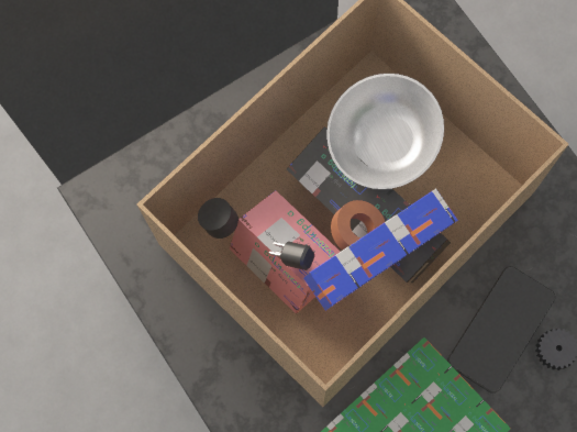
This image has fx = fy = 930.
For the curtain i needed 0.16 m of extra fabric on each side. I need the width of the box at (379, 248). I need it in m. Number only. 0.045
